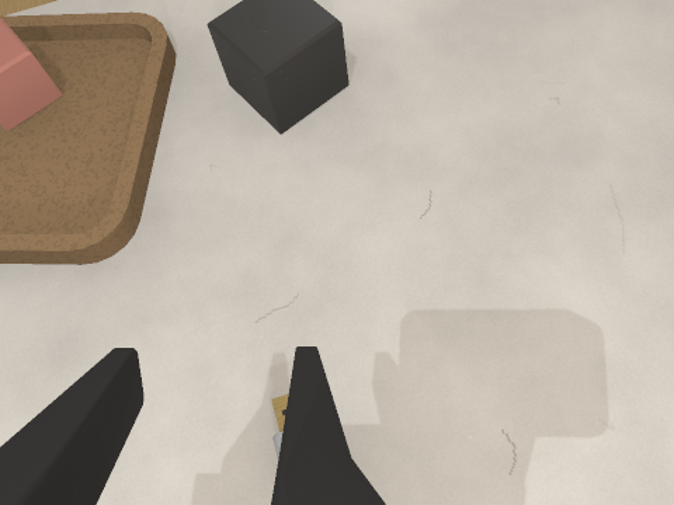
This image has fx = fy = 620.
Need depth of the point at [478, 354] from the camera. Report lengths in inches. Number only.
8.6
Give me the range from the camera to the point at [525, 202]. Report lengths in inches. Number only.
9.5
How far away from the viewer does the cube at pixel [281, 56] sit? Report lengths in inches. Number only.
9.3
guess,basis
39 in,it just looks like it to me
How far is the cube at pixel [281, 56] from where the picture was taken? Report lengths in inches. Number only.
9.3
